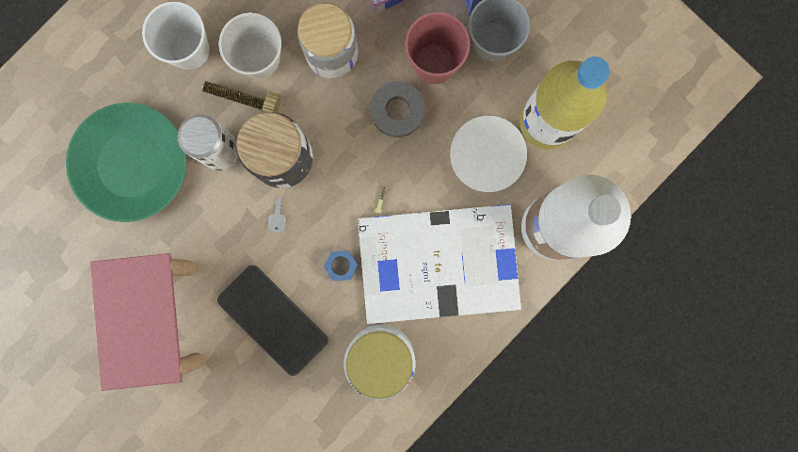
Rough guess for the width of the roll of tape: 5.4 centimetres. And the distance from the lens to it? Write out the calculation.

Real size ≈ 6.9 cm
Endpoints: (371, 109), (423, 109)
Size in pixels = 423 − 371 = 52 px
Focal length ≈ 940 px
Depth = focal length × real size / size in pixels = 940 × 6.9 / 52 = 124.7 cm
